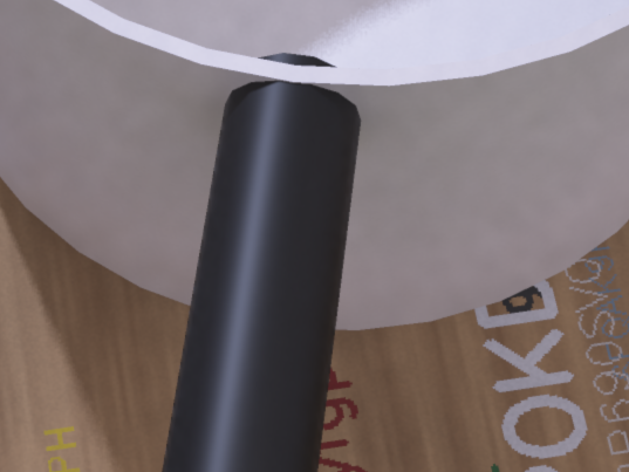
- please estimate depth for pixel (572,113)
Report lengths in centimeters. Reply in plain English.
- Estimated at 39.5 cm.
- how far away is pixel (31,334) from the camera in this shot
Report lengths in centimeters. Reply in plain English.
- The camera is 45.1 cm from pixel (31,334).
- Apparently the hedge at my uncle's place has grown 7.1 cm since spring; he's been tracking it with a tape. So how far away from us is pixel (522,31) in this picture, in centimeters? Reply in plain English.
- Roughly 48.2 cm from the viewpoint.
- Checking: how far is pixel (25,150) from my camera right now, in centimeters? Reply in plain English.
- The camera is 43.8 cm from pixel (25,150).
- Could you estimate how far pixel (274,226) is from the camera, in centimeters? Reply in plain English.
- It's 35.1 cm away.
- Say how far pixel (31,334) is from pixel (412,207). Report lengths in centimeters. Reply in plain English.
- It comes to 8.6 cm.
